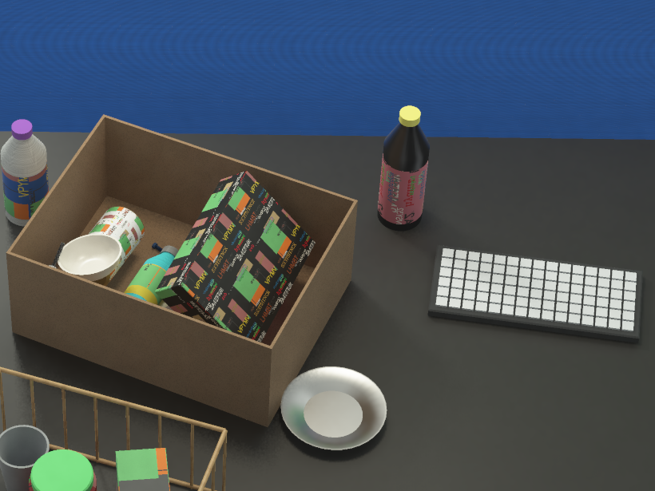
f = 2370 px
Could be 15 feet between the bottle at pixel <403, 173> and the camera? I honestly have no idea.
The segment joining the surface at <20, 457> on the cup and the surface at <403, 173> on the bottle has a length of 2.3 feet.
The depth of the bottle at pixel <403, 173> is 11.3 feet.
